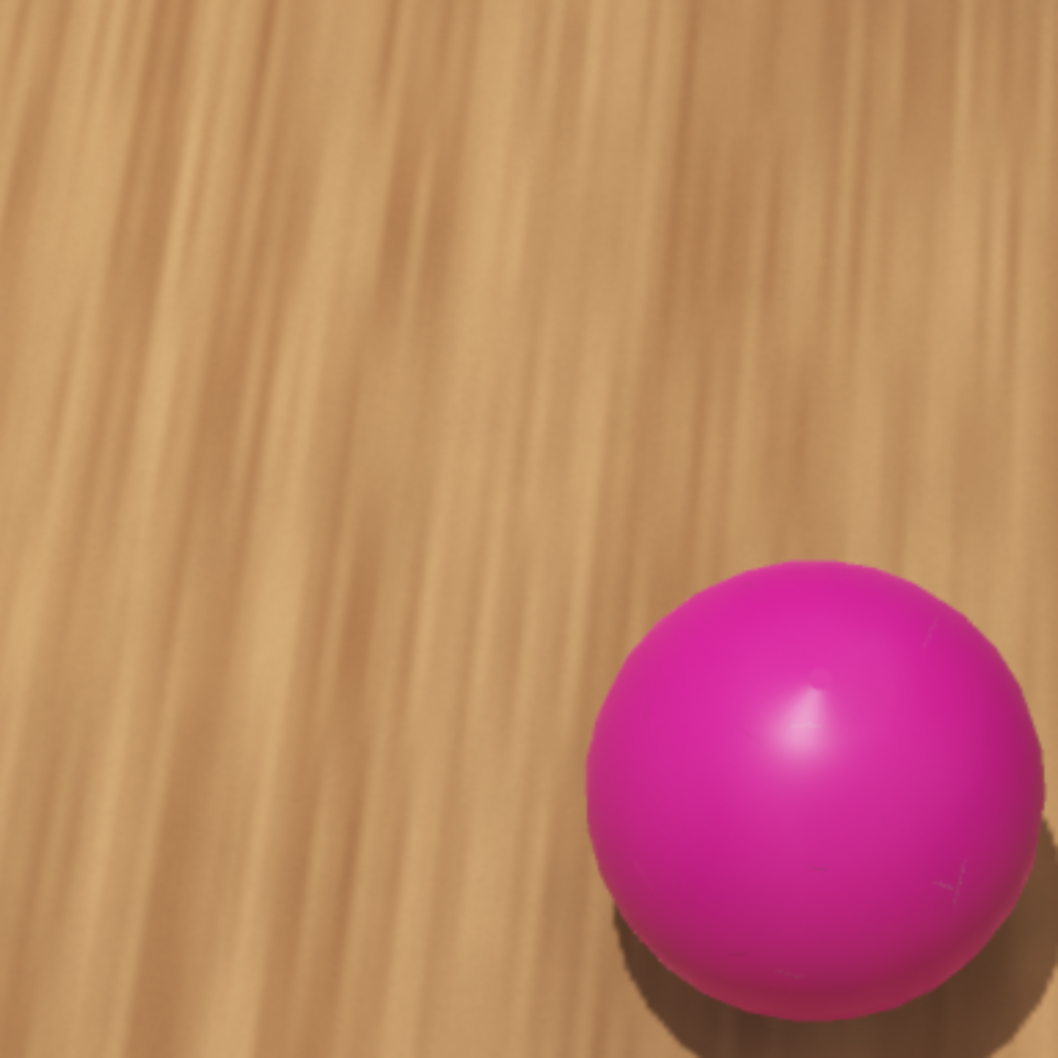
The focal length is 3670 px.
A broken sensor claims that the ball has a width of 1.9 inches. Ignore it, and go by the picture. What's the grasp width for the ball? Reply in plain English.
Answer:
My estimate is 1.6 inches.
